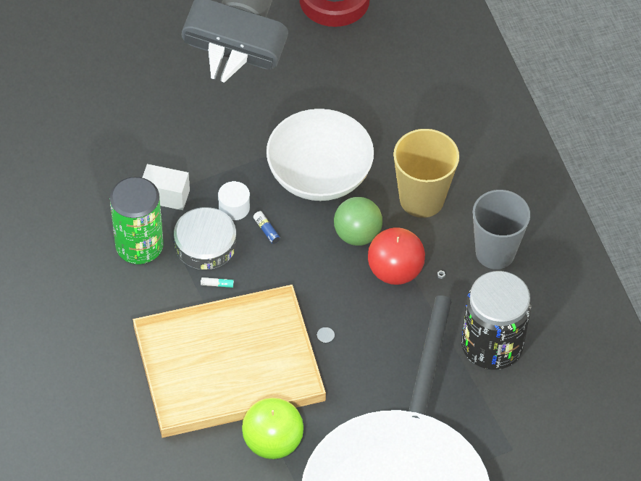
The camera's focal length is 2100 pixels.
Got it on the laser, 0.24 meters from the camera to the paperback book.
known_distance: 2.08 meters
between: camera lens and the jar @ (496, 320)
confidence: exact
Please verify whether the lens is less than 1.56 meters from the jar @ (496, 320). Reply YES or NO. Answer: NO
